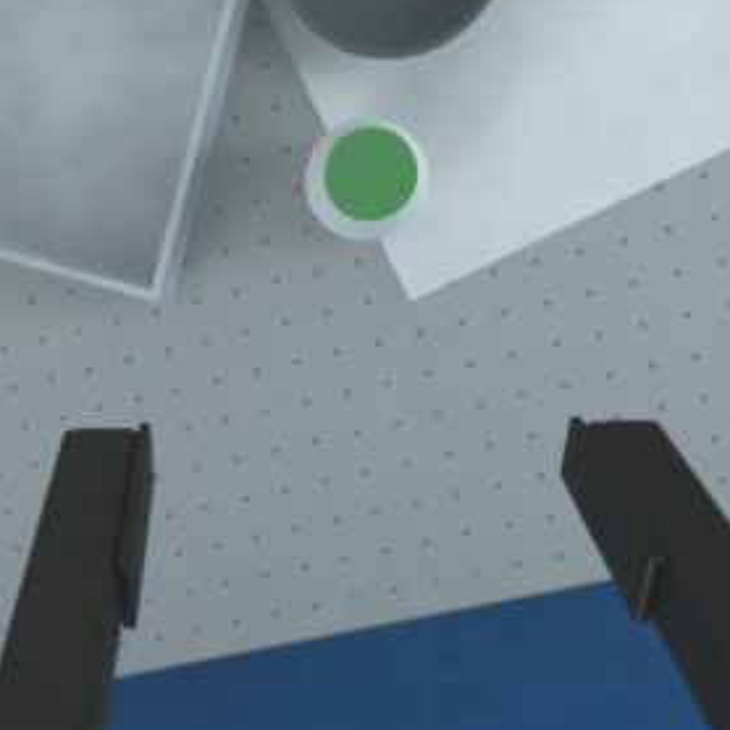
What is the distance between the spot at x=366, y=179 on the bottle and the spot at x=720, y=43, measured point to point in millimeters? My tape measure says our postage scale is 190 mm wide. 189 mm
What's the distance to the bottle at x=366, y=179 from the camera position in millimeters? 297 mm
